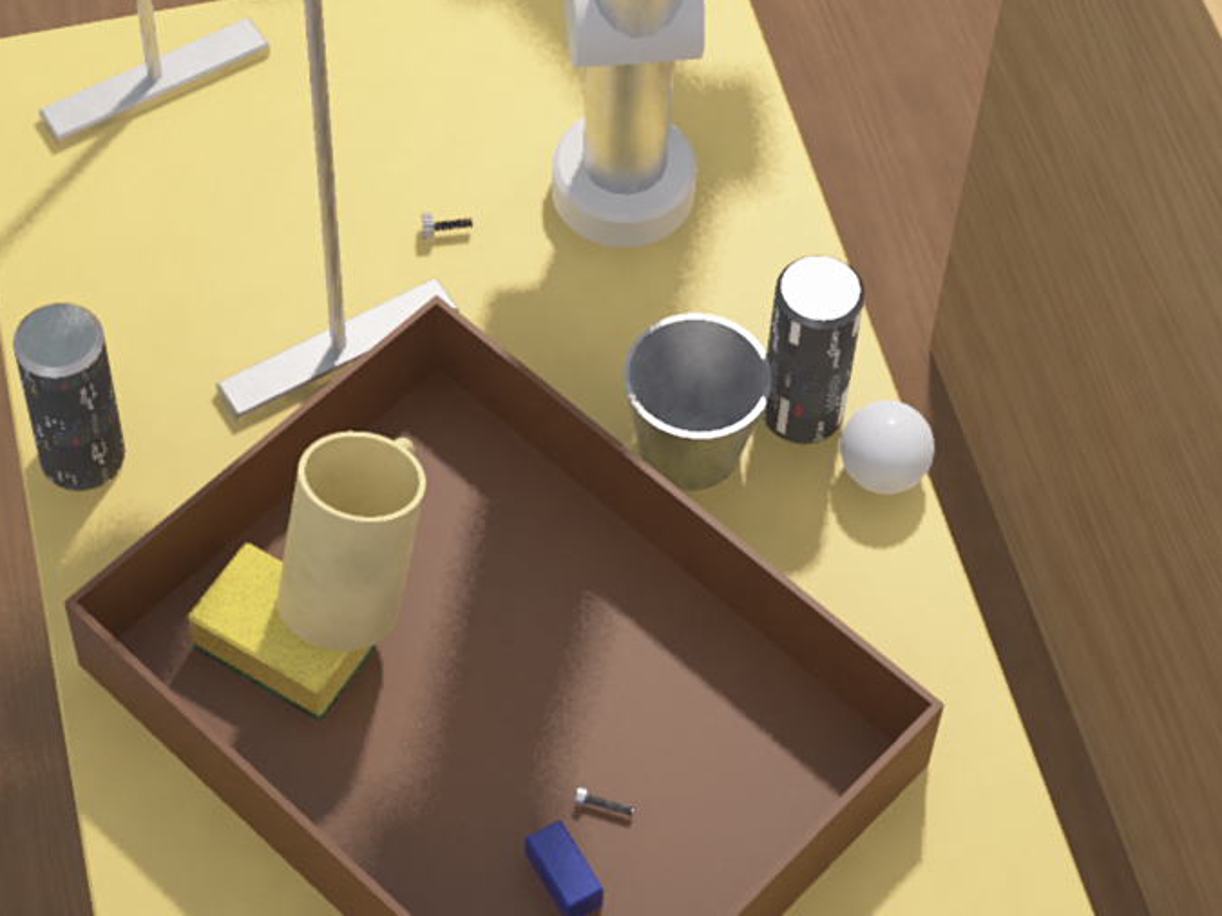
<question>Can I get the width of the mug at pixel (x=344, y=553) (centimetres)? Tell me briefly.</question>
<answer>Somewhere near 7 centimetres.</answer>
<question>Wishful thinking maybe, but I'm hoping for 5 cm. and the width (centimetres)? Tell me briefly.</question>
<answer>Approximately 7 centimetres.</answer>
